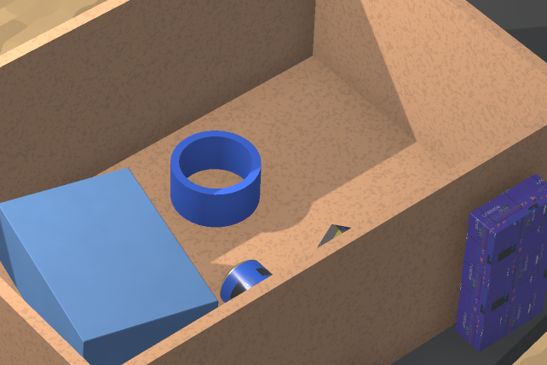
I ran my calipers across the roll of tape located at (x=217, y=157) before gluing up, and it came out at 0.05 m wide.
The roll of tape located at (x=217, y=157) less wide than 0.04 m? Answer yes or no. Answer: No.
